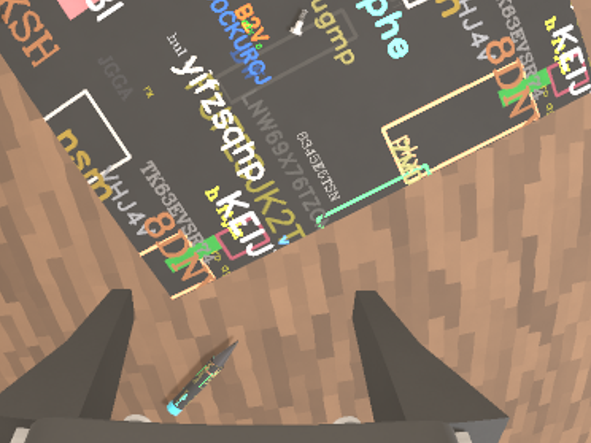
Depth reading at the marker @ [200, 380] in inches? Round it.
I'd estimate 20 inches.
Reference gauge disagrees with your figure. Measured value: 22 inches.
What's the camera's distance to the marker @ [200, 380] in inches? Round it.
22 inches, as you mentioned.
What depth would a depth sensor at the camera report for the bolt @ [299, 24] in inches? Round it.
That's 16 inches.
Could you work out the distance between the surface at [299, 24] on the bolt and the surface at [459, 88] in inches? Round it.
Straight line: 6 inches.
